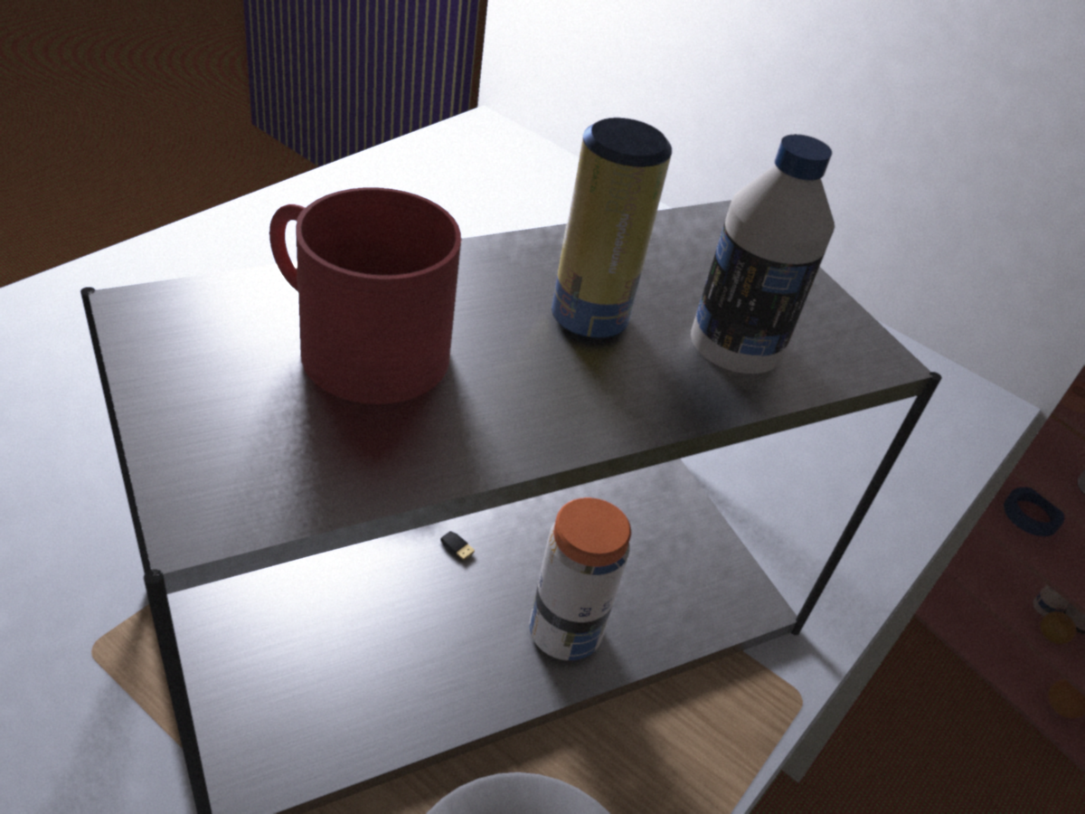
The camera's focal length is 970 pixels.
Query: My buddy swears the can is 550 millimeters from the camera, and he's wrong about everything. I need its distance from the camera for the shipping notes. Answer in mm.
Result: approximately 574 millimeters
